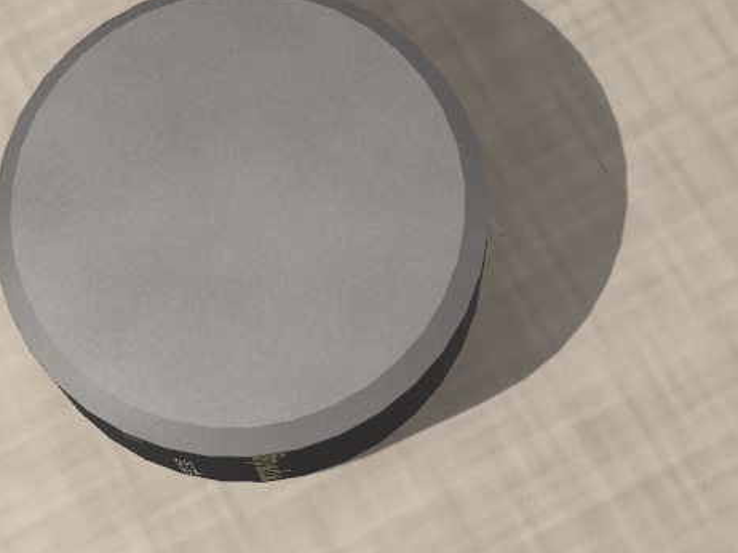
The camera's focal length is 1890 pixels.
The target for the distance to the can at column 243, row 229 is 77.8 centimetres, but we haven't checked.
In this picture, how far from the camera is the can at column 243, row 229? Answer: 31.6 centimetres.
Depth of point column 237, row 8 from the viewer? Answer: 32.7 centimetres.
